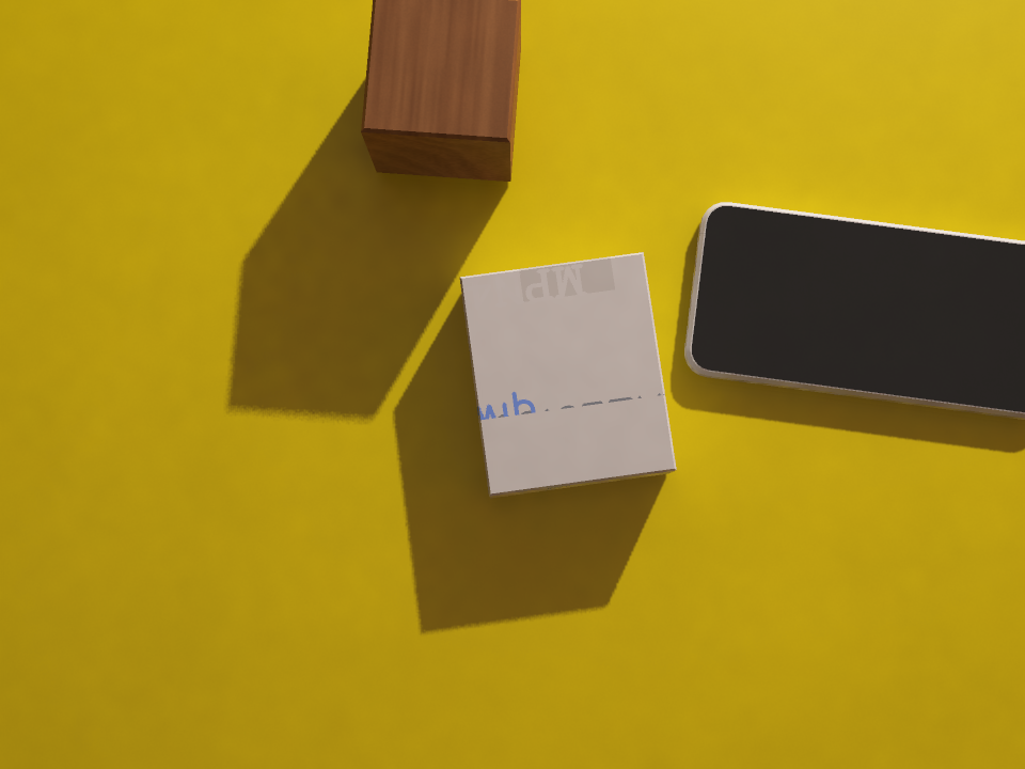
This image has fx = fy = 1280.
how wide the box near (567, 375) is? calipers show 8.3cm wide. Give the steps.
True size = 8.3 cm (your figure)
So the width is 8.3 cm.
